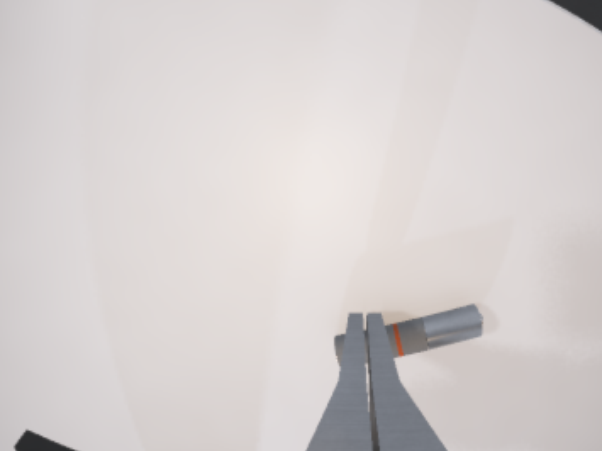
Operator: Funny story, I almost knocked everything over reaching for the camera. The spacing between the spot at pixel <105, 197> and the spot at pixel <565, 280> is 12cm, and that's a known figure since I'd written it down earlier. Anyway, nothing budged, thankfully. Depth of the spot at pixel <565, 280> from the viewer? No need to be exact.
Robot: ~8cm
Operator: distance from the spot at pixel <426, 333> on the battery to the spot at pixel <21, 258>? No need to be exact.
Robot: ~12cm
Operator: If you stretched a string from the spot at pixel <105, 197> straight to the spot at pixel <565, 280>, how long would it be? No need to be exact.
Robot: 12cm
